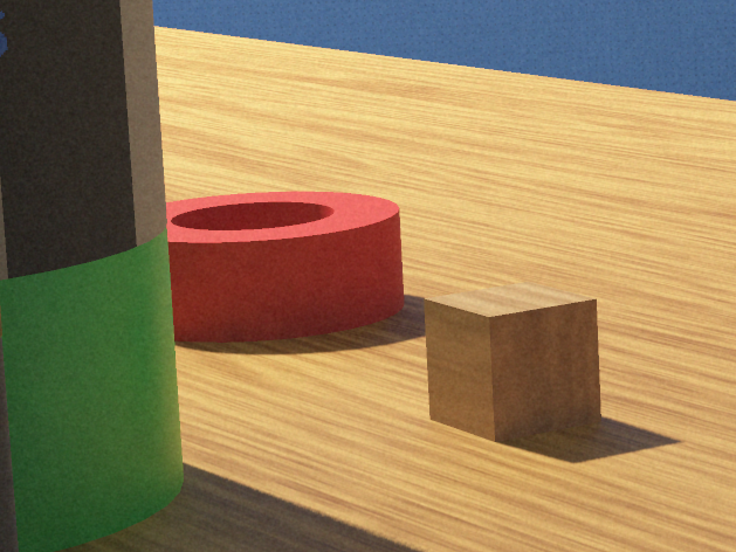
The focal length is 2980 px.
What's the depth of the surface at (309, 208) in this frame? About 591 mm.
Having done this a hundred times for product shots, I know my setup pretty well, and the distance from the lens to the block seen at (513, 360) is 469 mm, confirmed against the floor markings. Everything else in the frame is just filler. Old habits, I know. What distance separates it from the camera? 469 mm.
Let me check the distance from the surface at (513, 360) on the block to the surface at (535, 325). About 7 mm.
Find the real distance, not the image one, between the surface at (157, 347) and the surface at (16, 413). About 31 mm.
